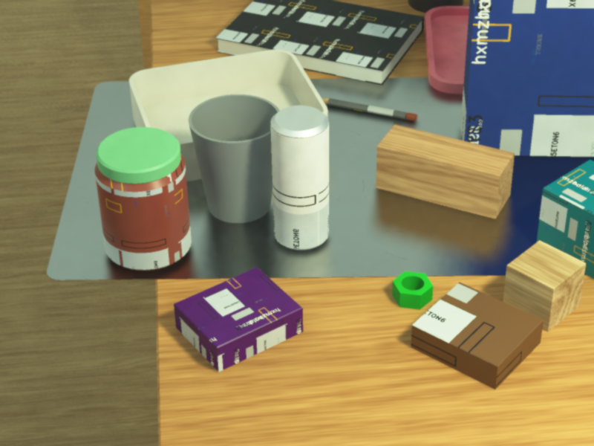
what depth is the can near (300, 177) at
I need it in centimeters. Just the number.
114.5
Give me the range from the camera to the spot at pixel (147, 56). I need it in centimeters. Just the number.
279.7
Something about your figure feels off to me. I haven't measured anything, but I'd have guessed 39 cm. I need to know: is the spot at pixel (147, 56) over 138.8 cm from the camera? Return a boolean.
True
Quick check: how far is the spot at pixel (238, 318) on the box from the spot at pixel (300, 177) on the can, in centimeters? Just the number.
15.1
